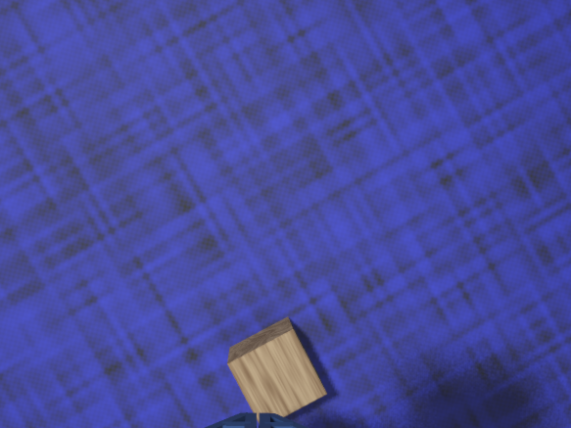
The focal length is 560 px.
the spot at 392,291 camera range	25.9 cm
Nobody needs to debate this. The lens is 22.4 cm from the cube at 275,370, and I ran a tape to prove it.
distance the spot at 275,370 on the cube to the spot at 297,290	4.3 cm
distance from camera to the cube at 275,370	22.4 cm
